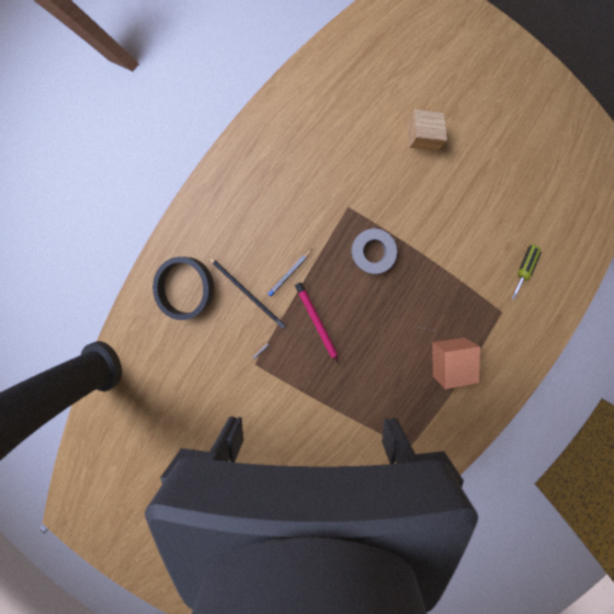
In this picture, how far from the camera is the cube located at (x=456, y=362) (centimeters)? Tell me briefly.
The distance between the lens and the cube located at (x=456, y=362) is 38.2 cm.

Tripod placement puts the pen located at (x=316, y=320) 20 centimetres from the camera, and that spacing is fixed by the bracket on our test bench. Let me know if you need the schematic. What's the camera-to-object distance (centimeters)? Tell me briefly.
In camera coordinates, the pen located at (x=316, y=320) has a depth of 20 cm.

